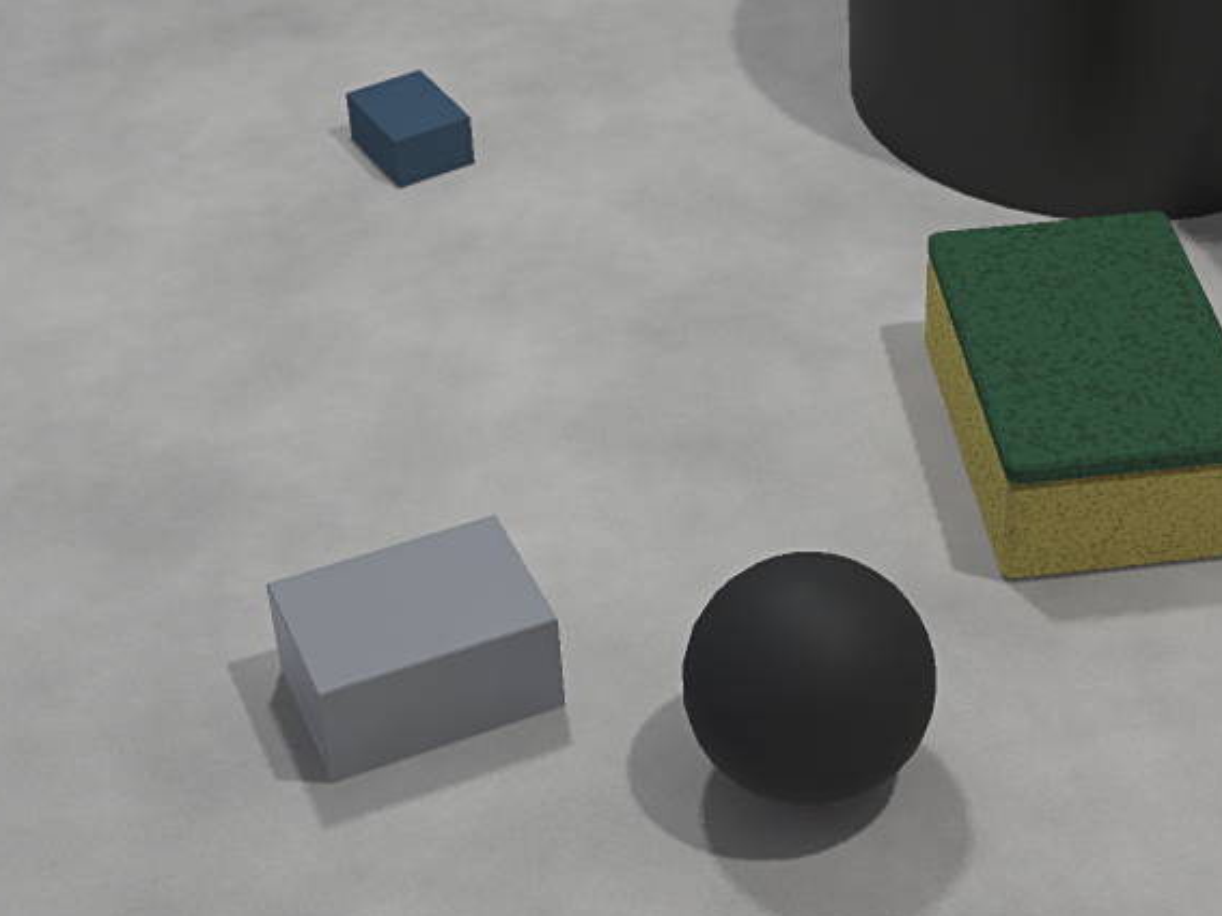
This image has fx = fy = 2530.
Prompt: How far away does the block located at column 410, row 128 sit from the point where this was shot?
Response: Roughly 77.1 cm.

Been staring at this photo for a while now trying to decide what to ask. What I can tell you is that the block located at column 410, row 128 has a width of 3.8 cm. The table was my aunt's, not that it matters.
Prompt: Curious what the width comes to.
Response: 3.8 cm wide.

